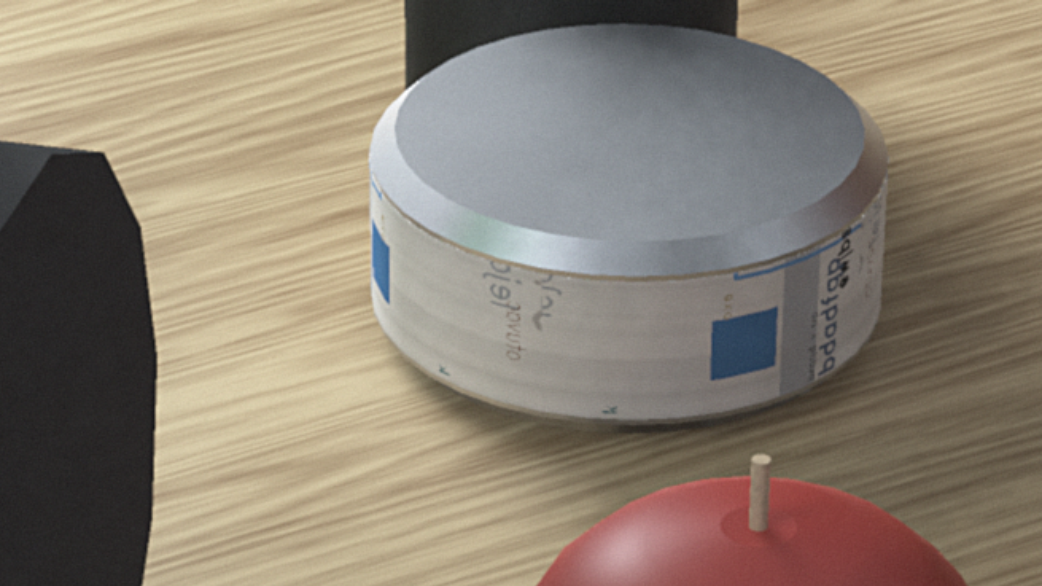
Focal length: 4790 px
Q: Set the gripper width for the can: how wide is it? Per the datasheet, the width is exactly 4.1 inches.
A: From what you told me, 4.1 inches.
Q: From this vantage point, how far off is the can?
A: 37.3 inches.
